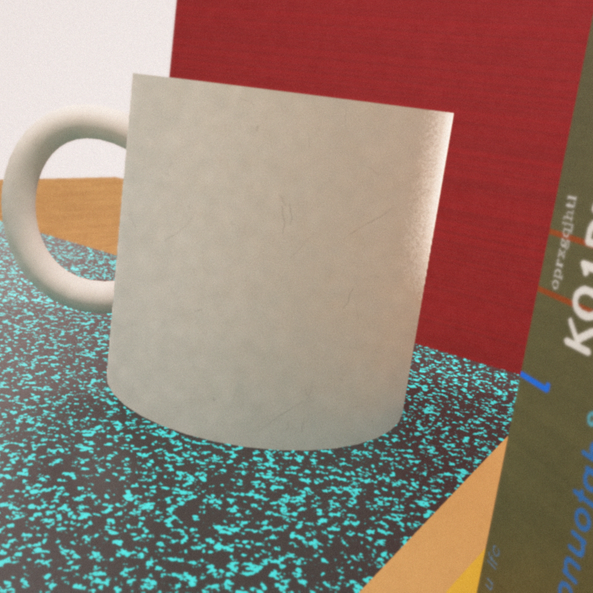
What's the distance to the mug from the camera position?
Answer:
I'd say 191 millimeters.
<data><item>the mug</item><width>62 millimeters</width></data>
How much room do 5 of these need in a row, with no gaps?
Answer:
Going by the figure you gave, it's 310 millimeters.
